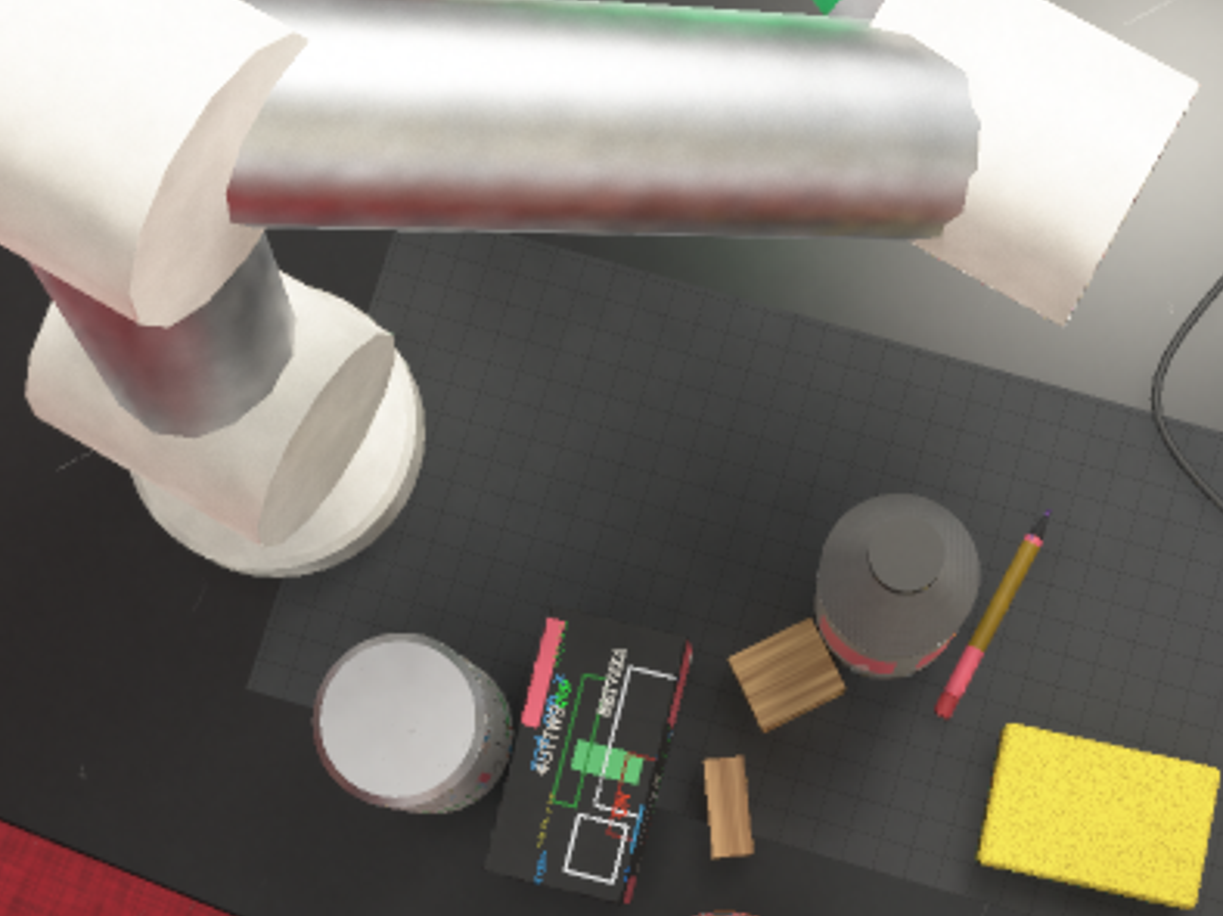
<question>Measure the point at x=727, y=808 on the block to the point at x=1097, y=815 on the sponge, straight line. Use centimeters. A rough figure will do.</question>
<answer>17</answer>
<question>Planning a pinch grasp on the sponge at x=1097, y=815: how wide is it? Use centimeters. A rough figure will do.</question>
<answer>6</answer>
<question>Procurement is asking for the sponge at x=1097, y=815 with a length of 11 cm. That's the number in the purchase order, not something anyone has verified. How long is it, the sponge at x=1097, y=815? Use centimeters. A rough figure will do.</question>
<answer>10</answer>
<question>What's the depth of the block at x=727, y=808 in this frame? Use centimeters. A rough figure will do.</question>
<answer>107</answer>
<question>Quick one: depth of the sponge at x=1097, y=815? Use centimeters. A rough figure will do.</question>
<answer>106</answer>
